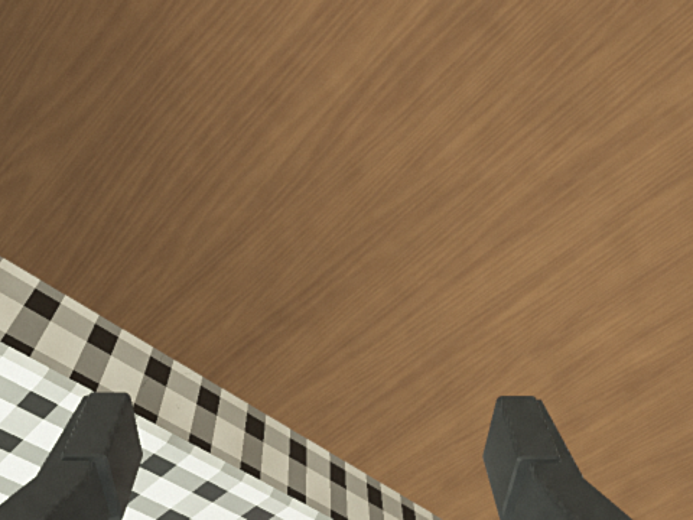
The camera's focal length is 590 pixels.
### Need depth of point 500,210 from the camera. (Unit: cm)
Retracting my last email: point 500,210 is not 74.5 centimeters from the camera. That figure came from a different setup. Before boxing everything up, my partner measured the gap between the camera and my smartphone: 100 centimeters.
roughly 83.3 centimeters

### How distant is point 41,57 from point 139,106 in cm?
roughly 11.9 centimeters

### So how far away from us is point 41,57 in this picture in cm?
roughly 68.9 centimeters

